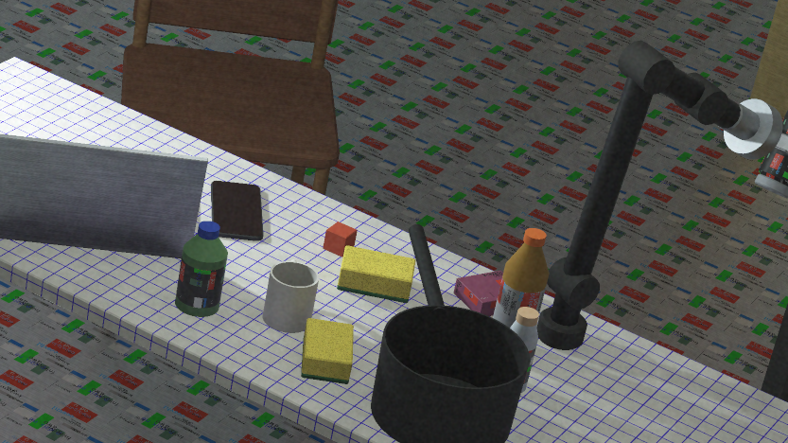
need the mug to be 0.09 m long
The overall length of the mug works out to 0.1 m.
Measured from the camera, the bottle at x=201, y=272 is 3.36 m away.
